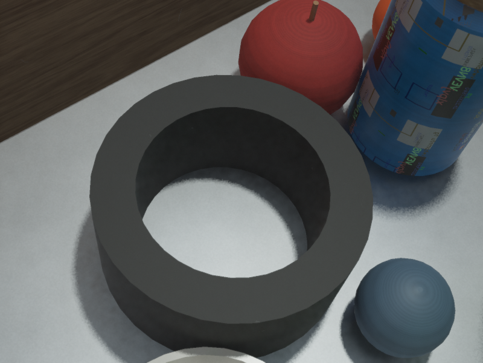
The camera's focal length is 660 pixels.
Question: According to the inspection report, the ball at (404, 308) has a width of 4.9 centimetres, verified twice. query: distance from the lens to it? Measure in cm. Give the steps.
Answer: Actual size ≈ 4.9 cm, as given
Opposite edges: (354, 307), (454, 307)
Size in pixels = 454 - 354 = 100 px
Distance from the camera = focal length · actual size / size in pixels = 660 · 4.9 / 100 = 32.3 cm
